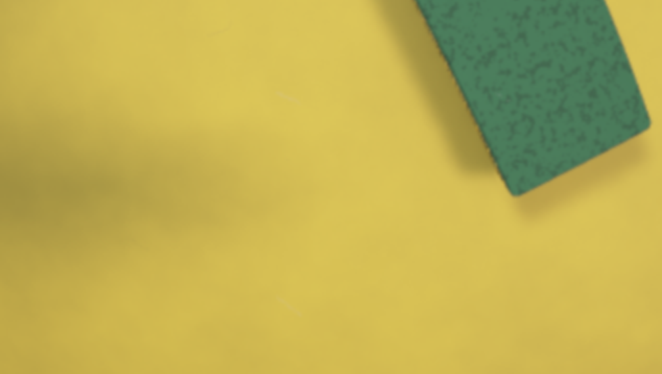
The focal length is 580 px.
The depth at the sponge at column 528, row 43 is 0.191 m.
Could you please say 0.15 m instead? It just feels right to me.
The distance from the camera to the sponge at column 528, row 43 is 0.191 m.
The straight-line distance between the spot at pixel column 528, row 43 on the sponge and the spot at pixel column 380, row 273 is 0.118 m.
